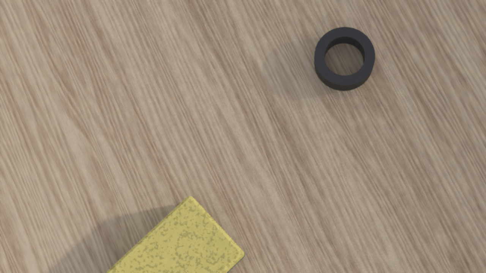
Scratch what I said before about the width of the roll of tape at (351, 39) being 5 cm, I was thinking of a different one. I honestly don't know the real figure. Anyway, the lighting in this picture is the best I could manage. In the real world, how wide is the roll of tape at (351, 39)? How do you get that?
Depth ~ 67.4 cm
Opposite edges: (314, 58), (374, 58)
Apparent size = 374 - 314 = 60 px
Focal length ~ 850 px
Actual size = depth * apparent size / focal length = 67.4 * 60 / 850 = 4.8 cm
